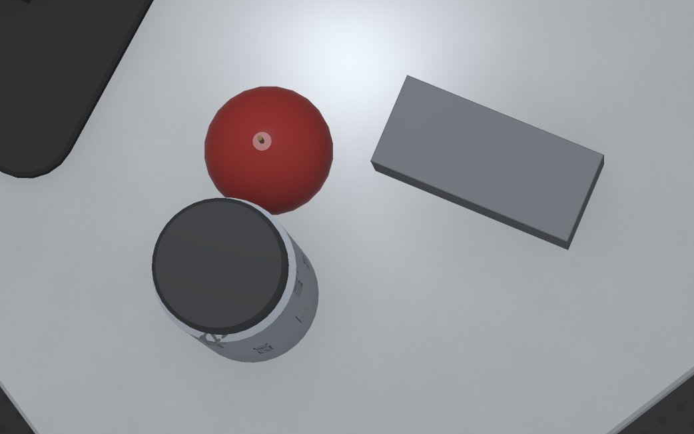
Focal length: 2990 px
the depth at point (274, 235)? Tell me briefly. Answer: Roughly 1.38 metres from the viewpoint.
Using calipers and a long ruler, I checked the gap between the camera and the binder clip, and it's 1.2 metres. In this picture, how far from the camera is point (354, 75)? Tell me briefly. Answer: Close to 1.53 metres.
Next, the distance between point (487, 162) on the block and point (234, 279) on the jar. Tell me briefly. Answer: Approximately 0.17 metres.
